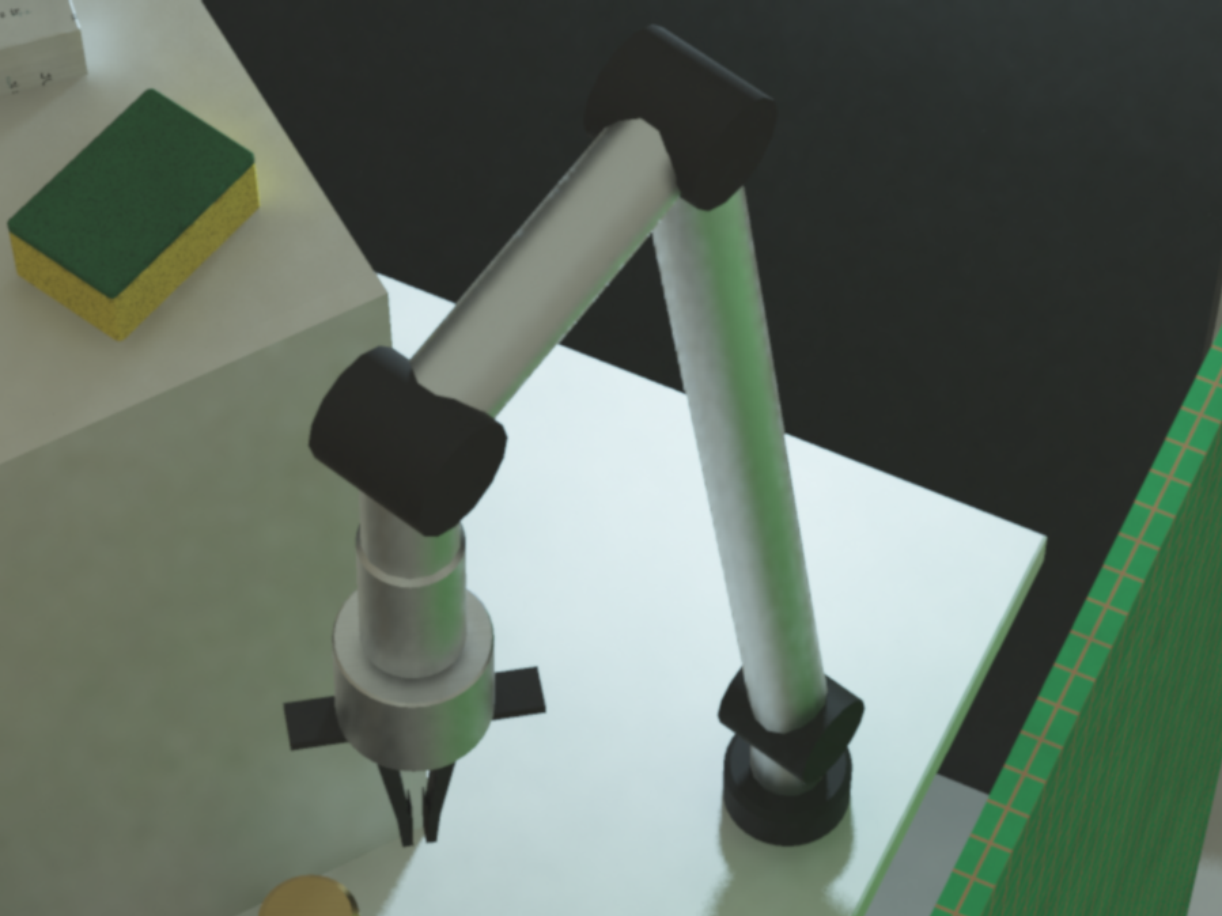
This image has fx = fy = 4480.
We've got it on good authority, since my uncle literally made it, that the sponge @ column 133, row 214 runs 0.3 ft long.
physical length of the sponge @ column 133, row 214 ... 0.3 ft
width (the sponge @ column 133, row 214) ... 0.2 ft
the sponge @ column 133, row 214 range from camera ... 5.6 ft
